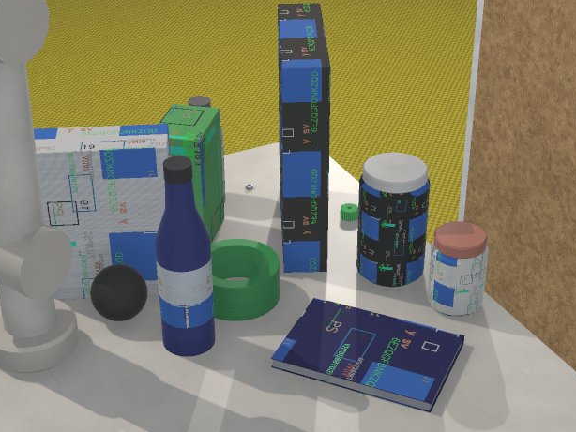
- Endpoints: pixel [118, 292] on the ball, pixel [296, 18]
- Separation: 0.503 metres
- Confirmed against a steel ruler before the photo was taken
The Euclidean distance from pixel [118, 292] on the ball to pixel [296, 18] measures 0.503 metres.
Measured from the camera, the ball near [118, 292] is 1.504 metres away.
